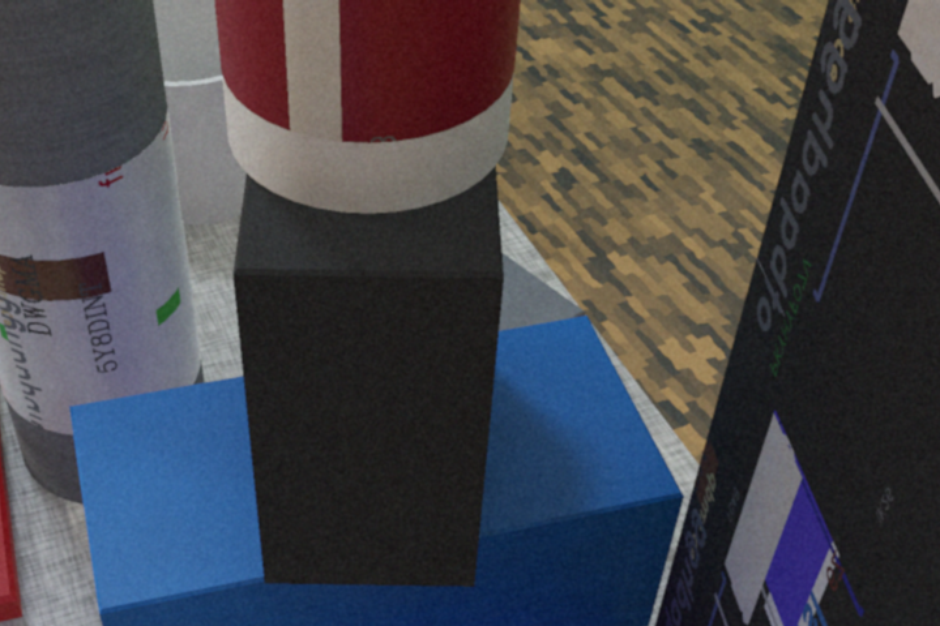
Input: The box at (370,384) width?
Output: roughly 4.7 cm
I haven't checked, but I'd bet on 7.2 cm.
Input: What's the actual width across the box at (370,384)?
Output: That'd be about 4.7 cm.
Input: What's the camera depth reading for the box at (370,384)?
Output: The camera is 24.8 cm from the box at (370,384).
